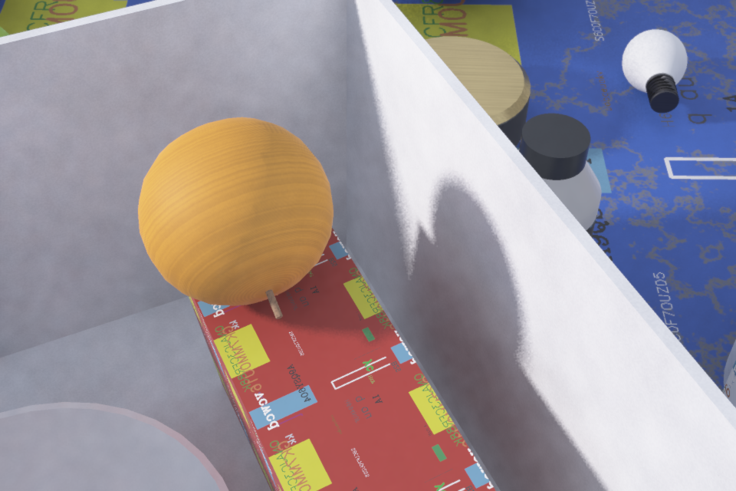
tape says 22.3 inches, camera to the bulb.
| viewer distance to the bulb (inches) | 22.3 |
